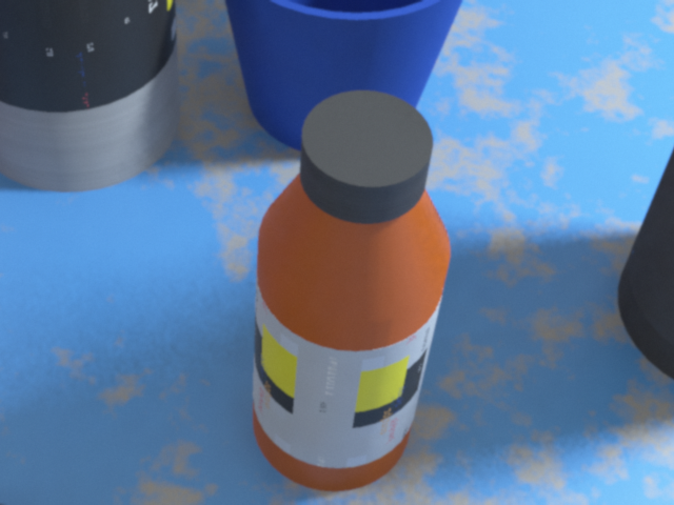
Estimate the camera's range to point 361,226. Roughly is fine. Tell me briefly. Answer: Around 11 inches.
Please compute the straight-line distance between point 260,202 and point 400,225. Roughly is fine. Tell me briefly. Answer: I'd say 6 inches.
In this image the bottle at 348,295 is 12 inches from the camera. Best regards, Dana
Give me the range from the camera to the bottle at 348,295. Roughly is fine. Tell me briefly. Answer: The camera is 12 inches from the bottle at 348,295.
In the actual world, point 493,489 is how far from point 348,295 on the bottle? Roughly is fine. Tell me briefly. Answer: 4 inches
